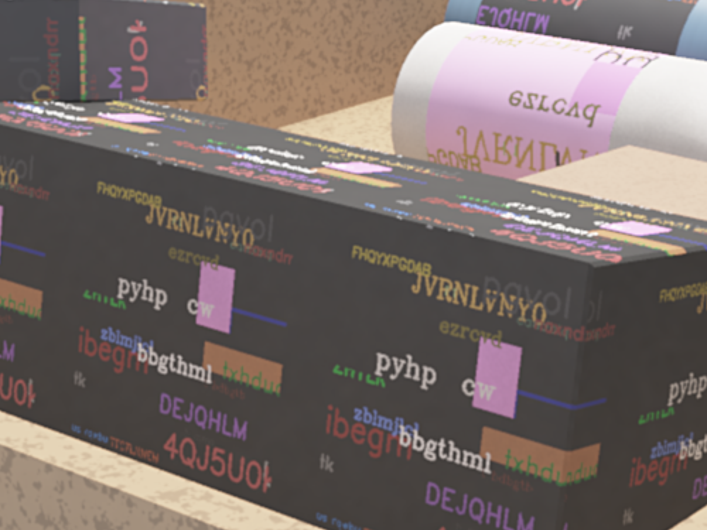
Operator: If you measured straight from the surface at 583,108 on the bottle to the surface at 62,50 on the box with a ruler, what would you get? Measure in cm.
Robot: around 18.3cm
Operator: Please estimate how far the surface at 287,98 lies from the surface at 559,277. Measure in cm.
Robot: around 42.5cm
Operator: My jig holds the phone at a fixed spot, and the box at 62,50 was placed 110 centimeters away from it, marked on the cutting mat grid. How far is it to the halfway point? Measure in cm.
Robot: 55cm
